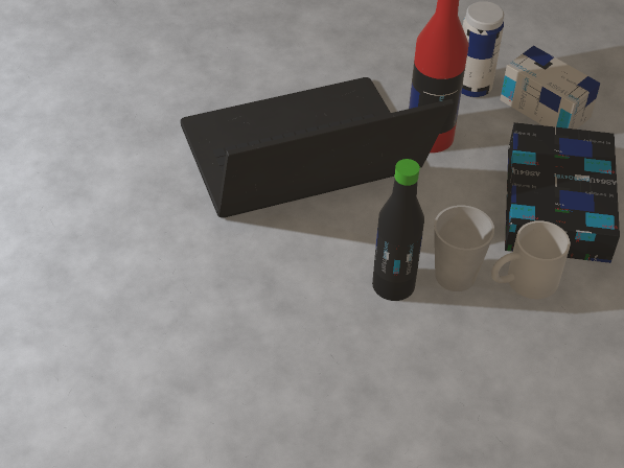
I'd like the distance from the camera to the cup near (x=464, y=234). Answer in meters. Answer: 1.58
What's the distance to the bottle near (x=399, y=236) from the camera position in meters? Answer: 1.47
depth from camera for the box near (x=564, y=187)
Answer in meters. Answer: 1.64
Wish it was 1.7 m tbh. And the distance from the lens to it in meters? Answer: 1.64
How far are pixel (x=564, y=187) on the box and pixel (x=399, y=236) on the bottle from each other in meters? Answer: 0.31
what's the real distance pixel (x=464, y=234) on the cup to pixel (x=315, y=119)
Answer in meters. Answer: 0.35
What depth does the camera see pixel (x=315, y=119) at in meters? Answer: 1.79
